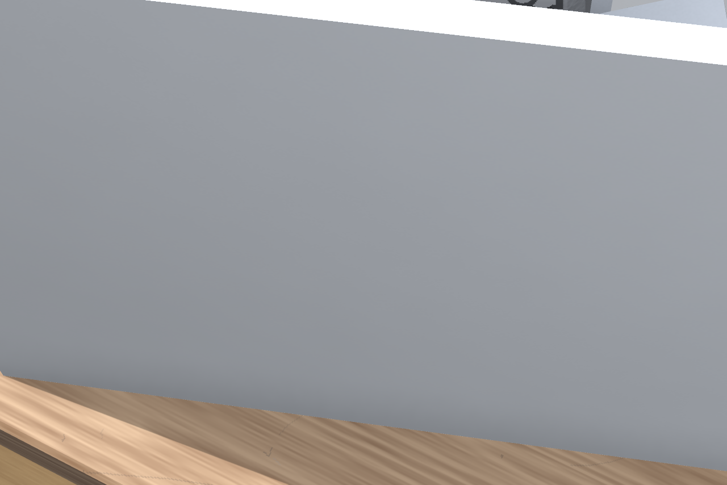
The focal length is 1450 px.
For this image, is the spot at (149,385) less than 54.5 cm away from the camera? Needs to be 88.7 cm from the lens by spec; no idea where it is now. Yes.
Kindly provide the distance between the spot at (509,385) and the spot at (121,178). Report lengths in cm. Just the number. 13.8
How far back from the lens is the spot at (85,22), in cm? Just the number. 27.1
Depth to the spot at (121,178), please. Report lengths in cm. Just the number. 32.7
